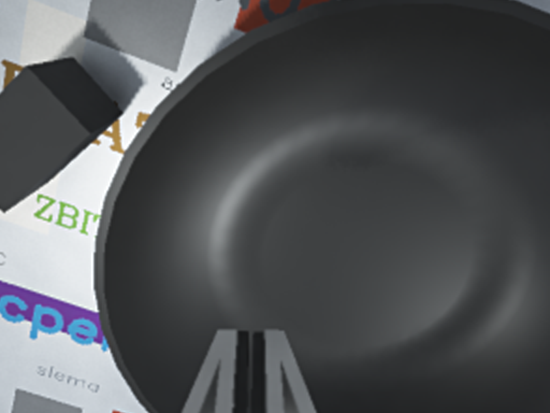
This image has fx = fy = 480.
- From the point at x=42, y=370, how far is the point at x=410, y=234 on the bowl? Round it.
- 16 cm.
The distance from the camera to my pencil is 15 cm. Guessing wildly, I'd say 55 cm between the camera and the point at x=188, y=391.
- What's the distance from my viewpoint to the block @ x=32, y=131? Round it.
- 13 cm.
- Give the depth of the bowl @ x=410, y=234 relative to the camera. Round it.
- 17 cm.
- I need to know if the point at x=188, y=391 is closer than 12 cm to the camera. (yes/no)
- No.
